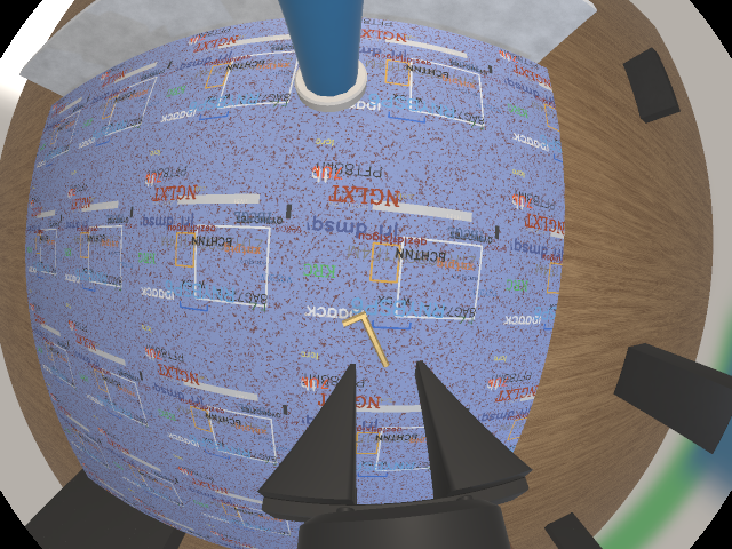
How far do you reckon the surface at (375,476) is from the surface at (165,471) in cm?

Around 43 centimeters, point to point.

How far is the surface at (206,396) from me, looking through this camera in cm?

30.4 centimeters or so.

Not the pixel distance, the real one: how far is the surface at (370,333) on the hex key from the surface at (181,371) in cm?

Somewhere around 28 centimeters.

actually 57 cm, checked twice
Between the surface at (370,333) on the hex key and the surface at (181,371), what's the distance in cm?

I get 57 centimeters.

